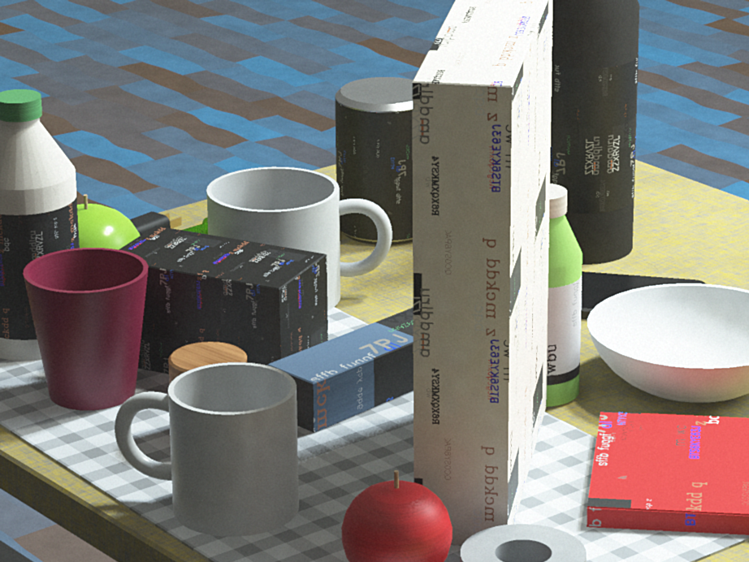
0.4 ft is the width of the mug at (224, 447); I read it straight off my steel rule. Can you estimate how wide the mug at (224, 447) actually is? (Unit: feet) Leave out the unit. 0.4
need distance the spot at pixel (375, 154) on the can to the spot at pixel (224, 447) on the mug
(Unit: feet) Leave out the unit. 1.7
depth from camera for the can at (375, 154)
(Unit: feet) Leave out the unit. 7.2
